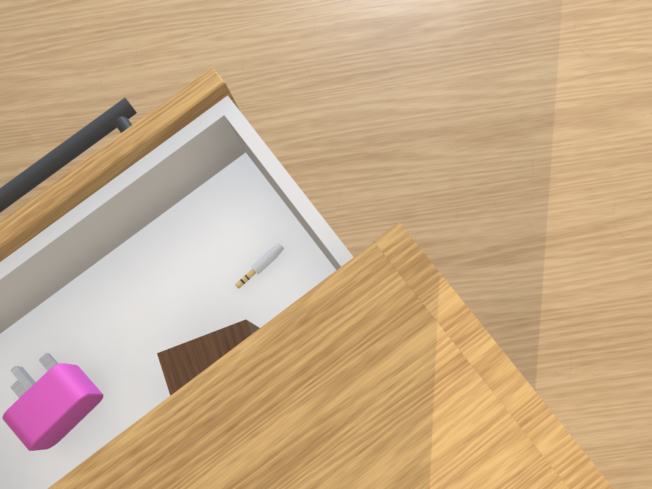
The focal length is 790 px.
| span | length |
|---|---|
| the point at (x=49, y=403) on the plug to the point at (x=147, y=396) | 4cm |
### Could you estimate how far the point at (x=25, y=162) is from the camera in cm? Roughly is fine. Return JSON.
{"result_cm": 60}

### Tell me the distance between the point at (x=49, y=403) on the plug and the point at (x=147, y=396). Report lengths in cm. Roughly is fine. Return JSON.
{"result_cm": 4}

